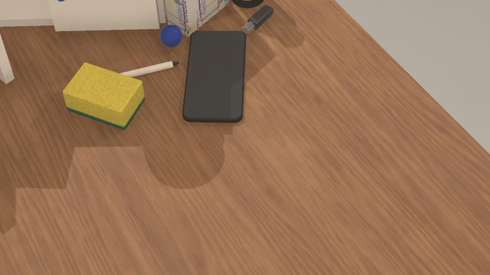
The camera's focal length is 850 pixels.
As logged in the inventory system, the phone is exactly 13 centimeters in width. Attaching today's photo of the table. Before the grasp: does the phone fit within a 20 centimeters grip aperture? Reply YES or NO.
YES.

